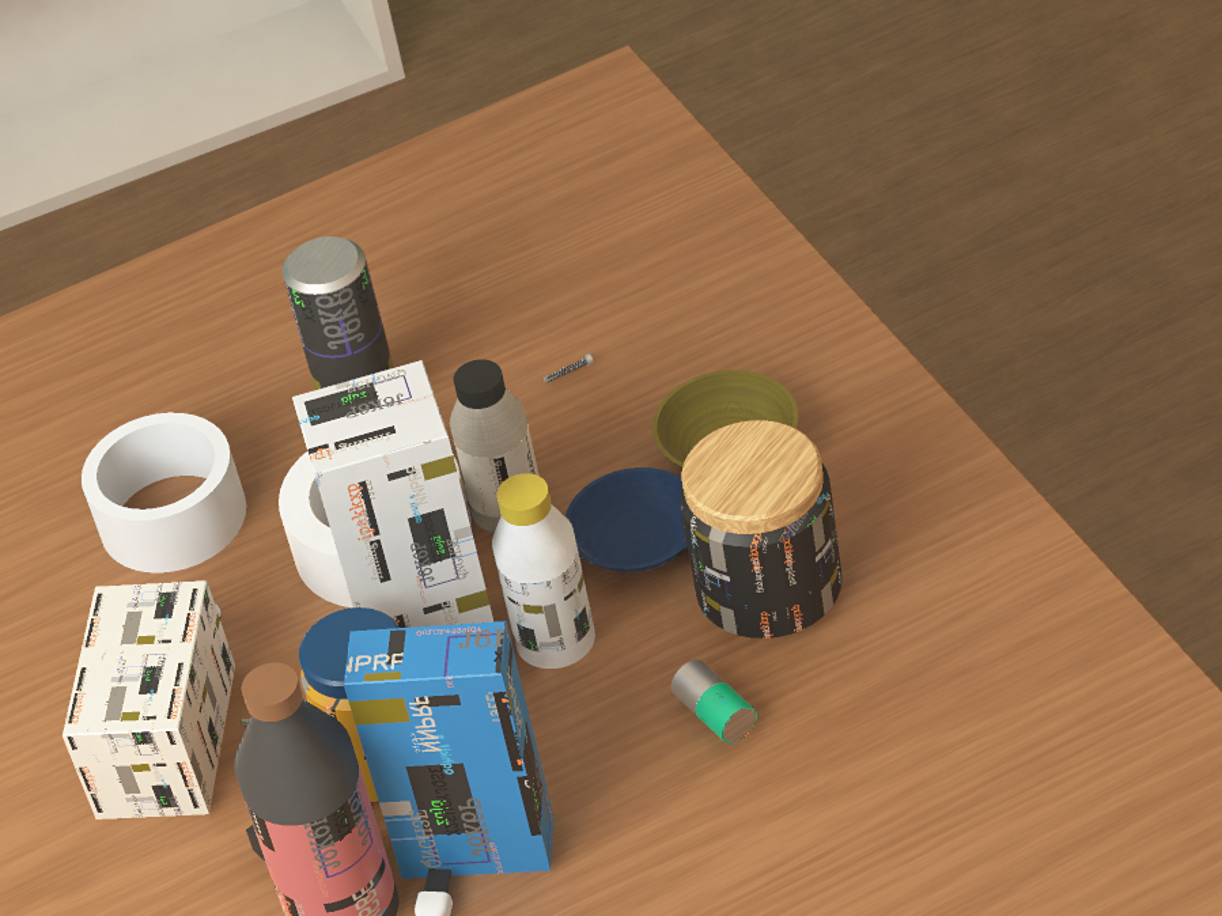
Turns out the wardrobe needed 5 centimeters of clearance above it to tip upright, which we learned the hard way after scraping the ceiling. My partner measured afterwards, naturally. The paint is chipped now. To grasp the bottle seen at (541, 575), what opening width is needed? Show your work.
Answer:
Depth ≈ 189.3 cm
Edges: (501, 579), (579, 561)
Size in pixels = √((579 - 501)² + (579 - 561)²) = 80 px
Focal length ≈ 3230 px
Real size = depth × size in pixels / focal length = 189.3 × 80 / 3230 = 4.7 cm
